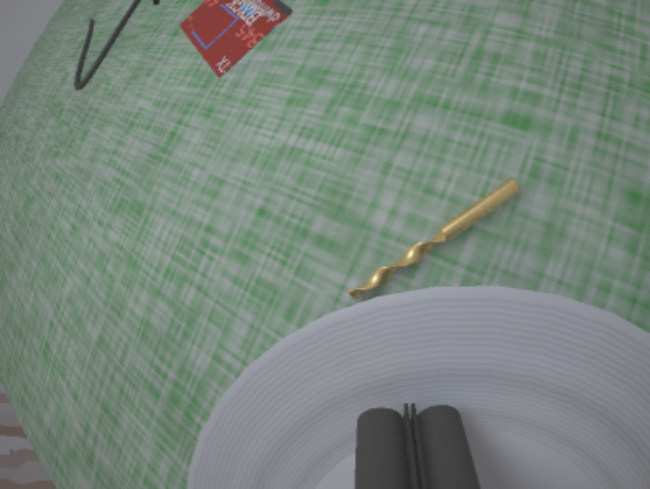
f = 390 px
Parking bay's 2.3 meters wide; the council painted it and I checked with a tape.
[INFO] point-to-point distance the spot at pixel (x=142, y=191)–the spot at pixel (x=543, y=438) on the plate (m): 0.21
